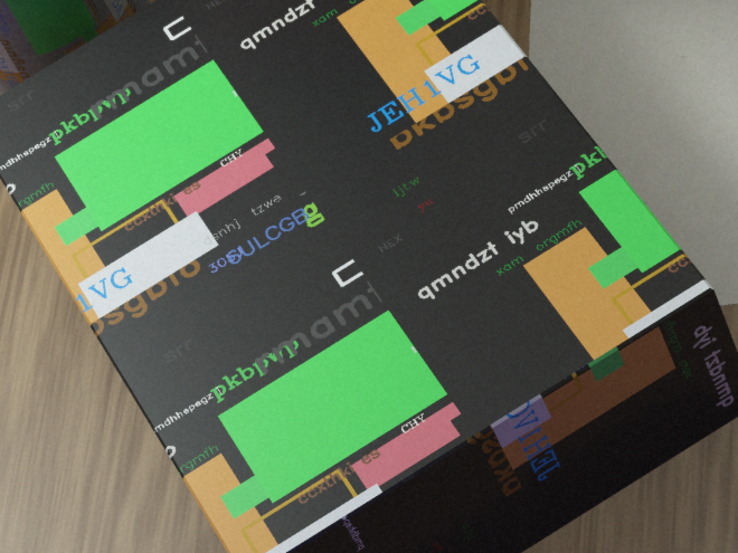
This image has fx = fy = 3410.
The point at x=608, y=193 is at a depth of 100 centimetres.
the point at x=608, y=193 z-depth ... 100 centimetres
